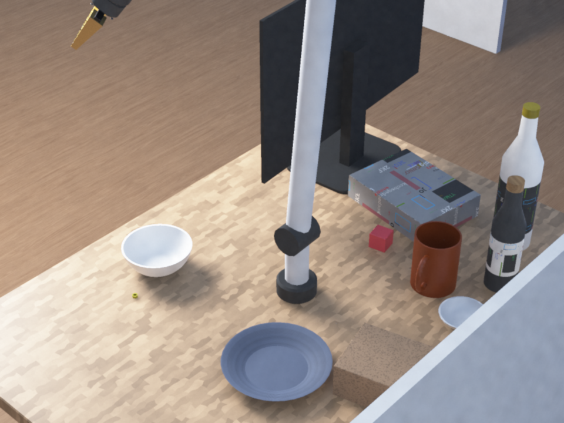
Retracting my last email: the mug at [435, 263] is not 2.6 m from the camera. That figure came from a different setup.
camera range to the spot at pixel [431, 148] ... 3.94 m
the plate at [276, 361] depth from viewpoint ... 1.81 m
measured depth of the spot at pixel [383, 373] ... 1.7 m
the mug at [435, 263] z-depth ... 1.9 m
